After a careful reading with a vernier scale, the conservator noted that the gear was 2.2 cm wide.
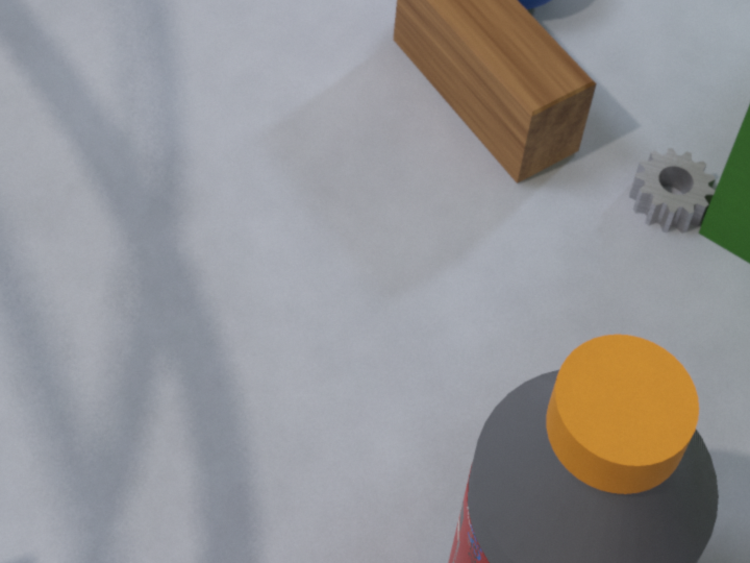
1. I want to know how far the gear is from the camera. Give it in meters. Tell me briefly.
Measured from the camera, the gear is 0.4 metres away.
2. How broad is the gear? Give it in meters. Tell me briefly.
The width across the gear works out to 0.022 metres.
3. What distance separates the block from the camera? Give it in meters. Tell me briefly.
The camera is separated from the block by 0.398 metres.
